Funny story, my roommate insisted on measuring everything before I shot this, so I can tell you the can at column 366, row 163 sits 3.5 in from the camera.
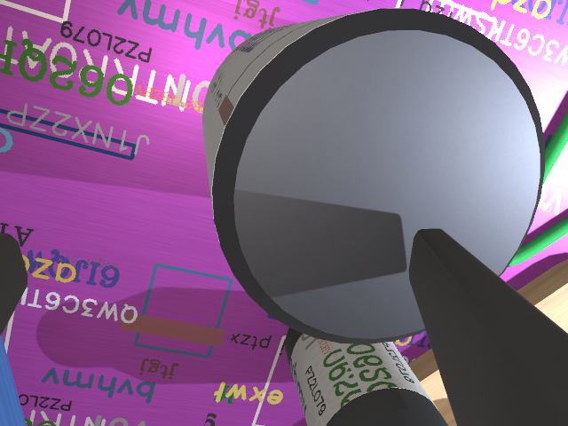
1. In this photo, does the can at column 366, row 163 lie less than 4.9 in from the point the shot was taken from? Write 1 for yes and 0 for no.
1
